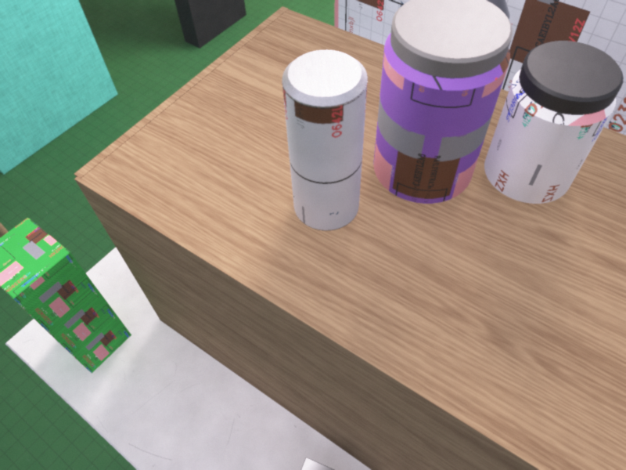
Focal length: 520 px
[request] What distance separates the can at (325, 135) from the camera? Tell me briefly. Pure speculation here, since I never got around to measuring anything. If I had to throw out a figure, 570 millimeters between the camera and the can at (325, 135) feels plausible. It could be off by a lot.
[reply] In camera coordinates, the can at (325, 135) has a depth of 328 millimeters.
